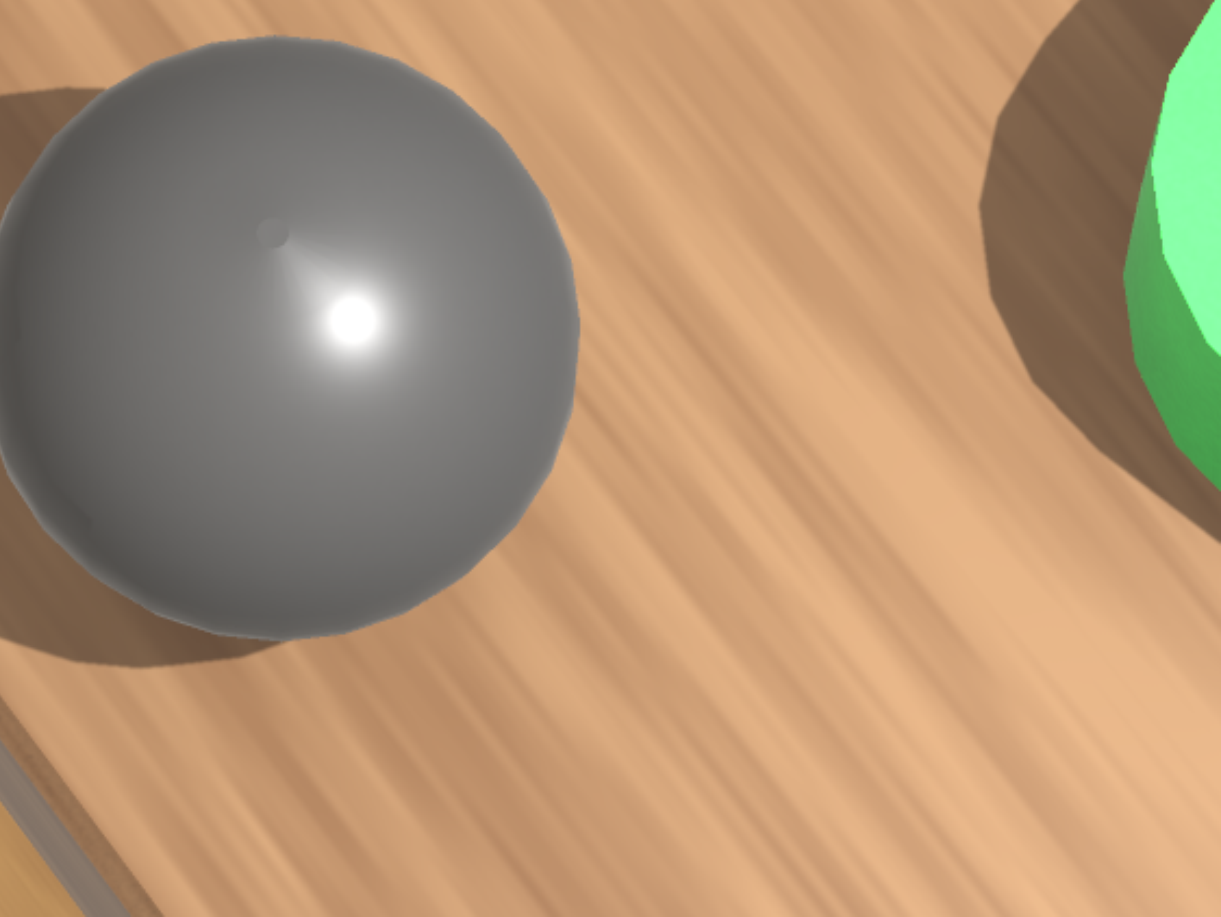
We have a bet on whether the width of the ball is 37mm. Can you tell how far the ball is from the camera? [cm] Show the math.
Real size ≈ 4.9 cm
Edge pixels: (65, 125), (489, 549)
Size in the image = √((489 - 65)² + (549 - 125)²) = 600 px
Focal length ≈ 7440 px
Distance = focal length × real size / size in the image = 7440 × 4.9 / 600 = 60.8 cm
